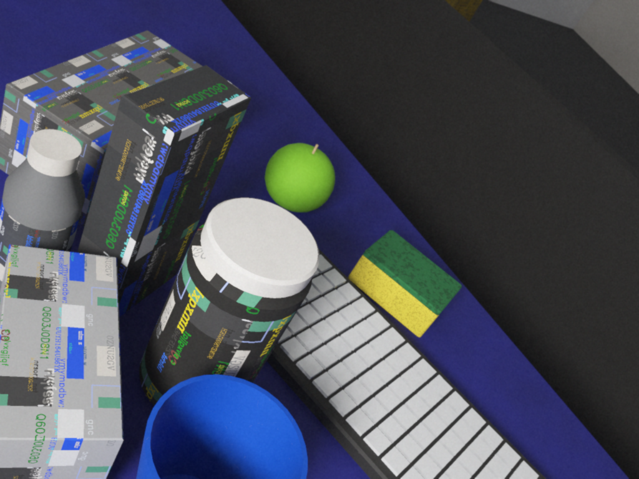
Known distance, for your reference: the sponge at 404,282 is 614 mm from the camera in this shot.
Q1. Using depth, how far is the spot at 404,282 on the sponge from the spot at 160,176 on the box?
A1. About 281 mm.

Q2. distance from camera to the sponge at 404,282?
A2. 614 mm.

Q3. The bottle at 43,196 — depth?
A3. About 421 mm.

